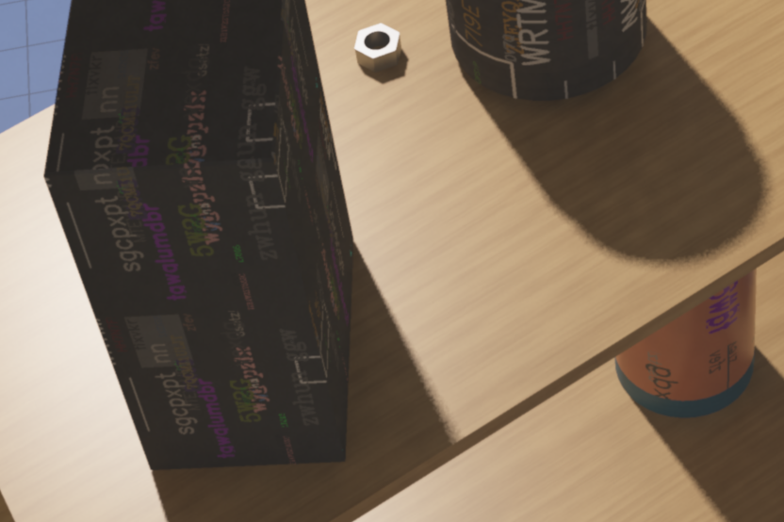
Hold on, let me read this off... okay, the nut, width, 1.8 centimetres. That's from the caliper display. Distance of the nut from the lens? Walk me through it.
True span = 1.8 cm (from the question)
Opposite edges: (357, 55), (399, 40)
Span in the image = sqrt((399 - 357)^2 + (55 - 40)^2) = 45 px
Focal length ≈ 2170 px
Distance from the camera = focal length * true span / span in the image = 2170 * 1.8 / 45 = 86.8 cm
